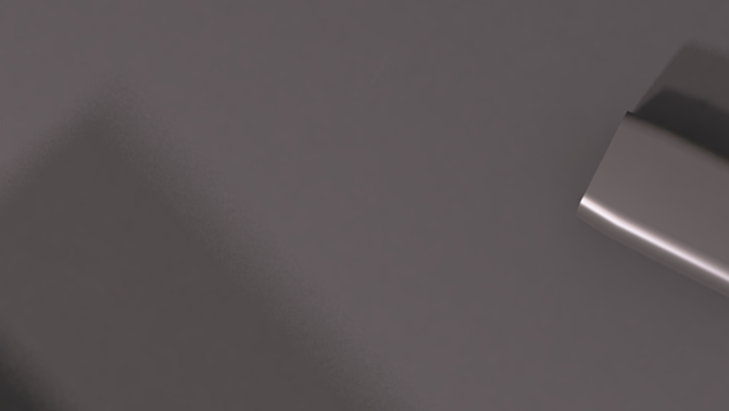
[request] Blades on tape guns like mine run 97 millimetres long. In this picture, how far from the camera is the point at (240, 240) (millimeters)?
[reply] 440 millimetres
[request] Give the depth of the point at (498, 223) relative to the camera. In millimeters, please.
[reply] 439 millimetres
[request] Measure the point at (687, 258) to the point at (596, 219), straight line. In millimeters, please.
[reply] 14 millimetres
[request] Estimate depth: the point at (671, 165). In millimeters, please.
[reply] 429 millimetres
